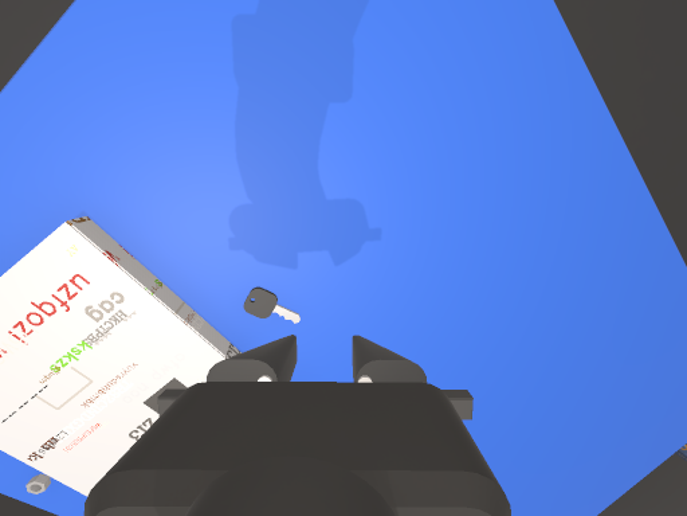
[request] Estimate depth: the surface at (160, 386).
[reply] Its depth is about 9 in.
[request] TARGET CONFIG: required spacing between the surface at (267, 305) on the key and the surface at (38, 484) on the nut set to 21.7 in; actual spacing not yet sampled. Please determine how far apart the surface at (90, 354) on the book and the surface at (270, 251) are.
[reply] The distance is about 5.7 in.
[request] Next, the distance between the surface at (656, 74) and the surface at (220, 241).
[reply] ~60.9 in
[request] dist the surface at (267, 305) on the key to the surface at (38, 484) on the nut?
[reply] Just about 9.7 in.
